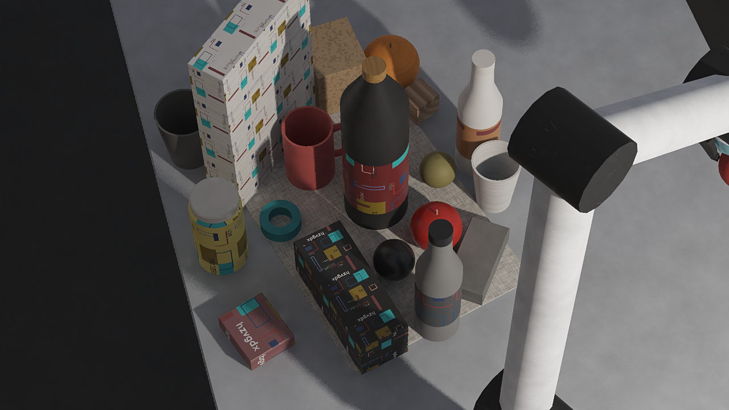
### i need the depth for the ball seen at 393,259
approx. 2.22 meters

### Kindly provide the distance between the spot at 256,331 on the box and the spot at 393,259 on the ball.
approx. 0.2 meters

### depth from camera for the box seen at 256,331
approx. 2.2 meters

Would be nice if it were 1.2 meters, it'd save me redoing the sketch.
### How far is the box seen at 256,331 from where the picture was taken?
approx. 2.2 meters

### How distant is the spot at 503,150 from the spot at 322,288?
approx. 0.32 meters

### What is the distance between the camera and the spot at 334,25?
approx. 2.38 meters

